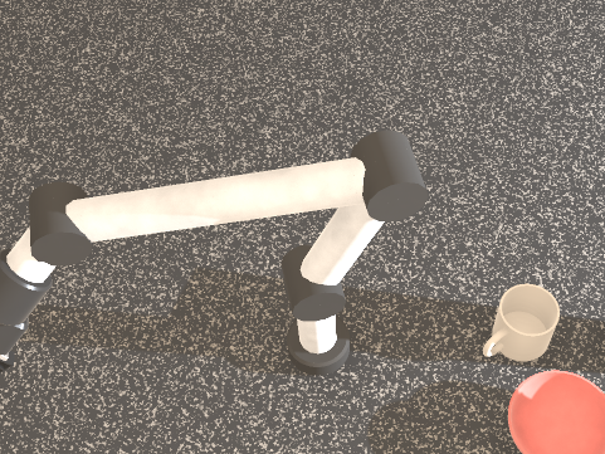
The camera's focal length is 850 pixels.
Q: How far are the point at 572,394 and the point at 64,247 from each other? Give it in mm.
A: 671
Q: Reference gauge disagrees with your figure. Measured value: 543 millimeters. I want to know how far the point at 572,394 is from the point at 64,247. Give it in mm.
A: 543
